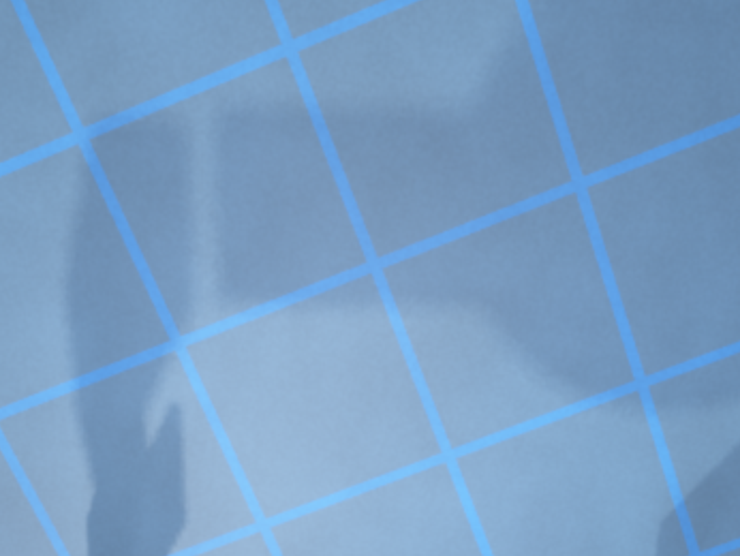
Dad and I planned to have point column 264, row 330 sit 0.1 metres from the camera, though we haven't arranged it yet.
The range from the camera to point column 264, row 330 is 0.12 metres.
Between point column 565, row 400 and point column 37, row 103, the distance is 0.1 metres.
